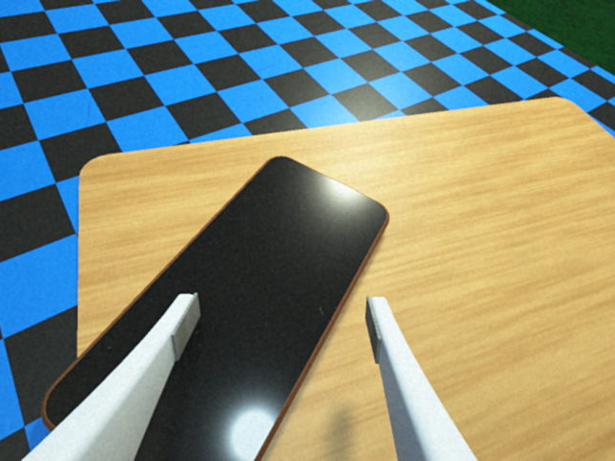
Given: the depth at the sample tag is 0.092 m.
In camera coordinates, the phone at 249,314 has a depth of 0.14 m.
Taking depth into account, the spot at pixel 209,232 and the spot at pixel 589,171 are 0.24 m apart.
